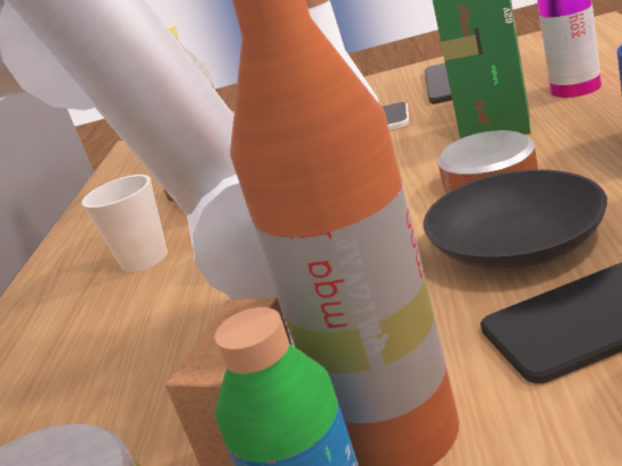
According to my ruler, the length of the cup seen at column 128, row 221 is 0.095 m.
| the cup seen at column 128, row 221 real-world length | 0.095 m |
